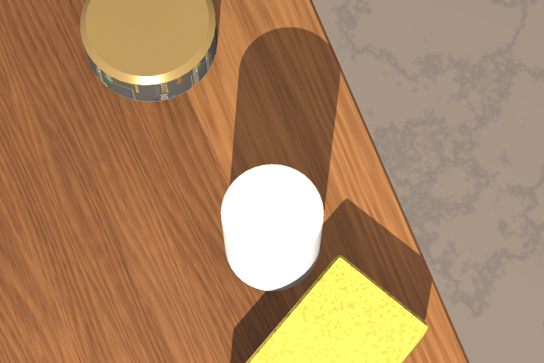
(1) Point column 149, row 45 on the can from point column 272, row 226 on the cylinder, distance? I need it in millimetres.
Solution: 151 millimeters.
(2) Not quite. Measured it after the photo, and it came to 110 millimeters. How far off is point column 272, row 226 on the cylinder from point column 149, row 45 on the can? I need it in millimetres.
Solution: 110 millimeters.
